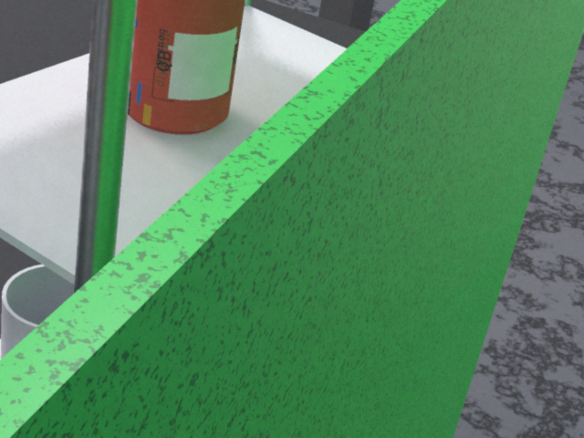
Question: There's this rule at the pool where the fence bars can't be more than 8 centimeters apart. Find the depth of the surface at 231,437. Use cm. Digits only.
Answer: 50

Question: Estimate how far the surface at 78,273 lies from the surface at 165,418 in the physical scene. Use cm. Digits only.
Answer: 22

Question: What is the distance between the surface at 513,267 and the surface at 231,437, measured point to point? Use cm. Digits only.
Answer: 236

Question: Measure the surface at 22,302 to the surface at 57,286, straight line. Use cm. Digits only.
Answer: 3

